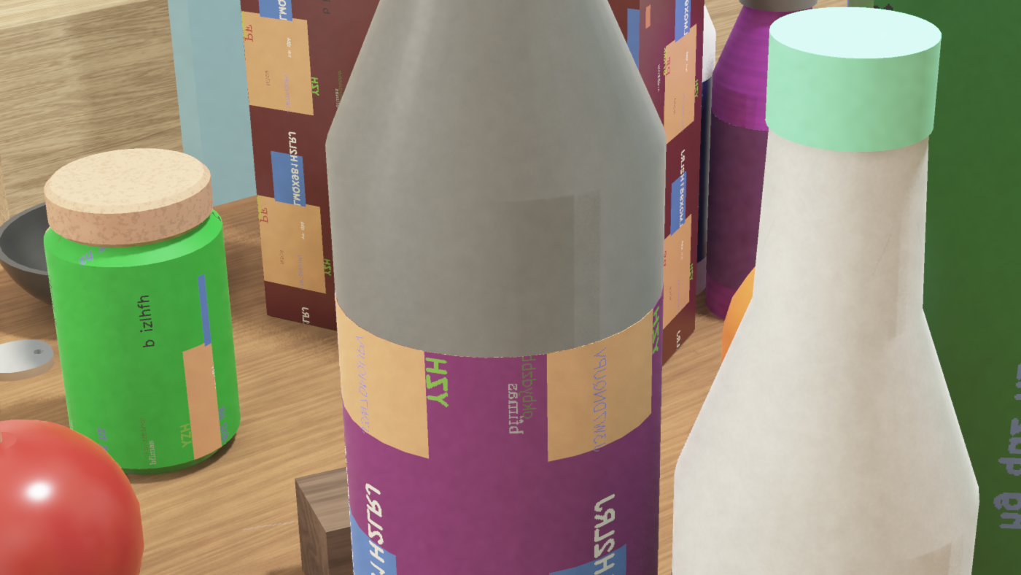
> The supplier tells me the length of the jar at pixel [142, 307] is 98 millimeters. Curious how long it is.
98 millimeters
